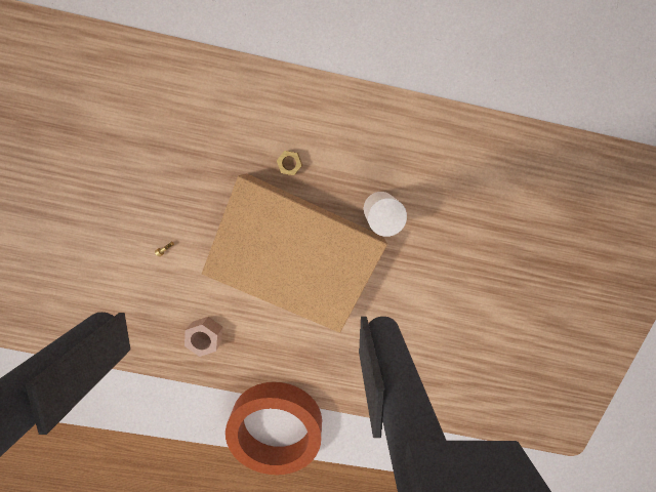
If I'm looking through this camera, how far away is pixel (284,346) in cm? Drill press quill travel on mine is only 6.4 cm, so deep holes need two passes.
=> 34.5
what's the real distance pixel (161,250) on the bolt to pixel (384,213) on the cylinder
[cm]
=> 21.4
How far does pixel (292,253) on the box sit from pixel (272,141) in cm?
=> 10
